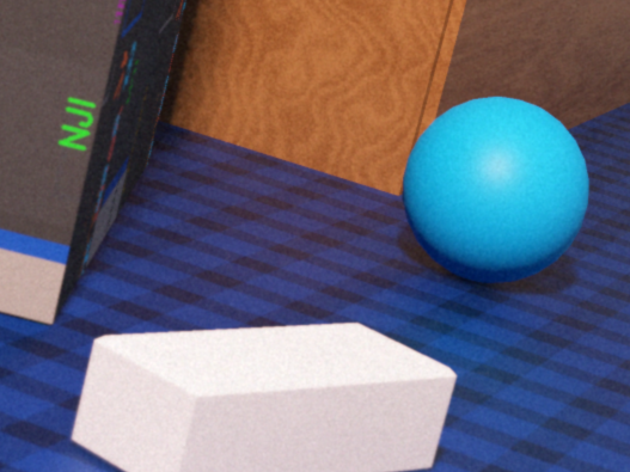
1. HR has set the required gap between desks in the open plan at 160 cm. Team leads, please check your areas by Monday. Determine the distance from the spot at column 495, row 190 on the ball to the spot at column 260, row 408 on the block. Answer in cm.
18.6 cm
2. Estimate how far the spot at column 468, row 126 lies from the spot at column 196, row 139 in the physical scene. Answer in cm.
12.5 cm
